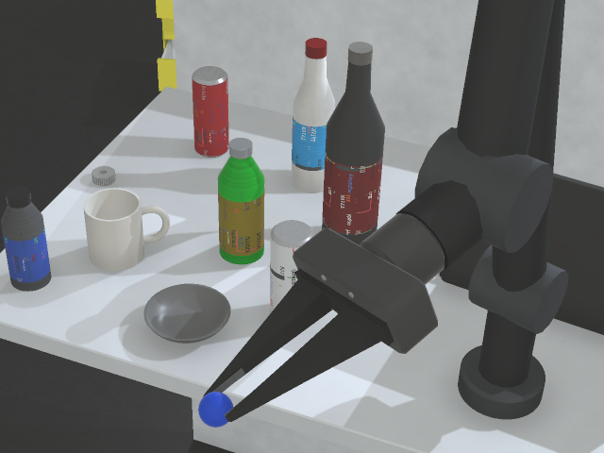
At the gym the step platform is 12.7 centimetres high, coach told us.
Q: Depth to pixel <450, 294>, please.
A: 148.7 centimetres
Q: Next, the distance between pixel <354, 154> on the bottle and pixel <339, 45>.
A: 40.7 centimetres
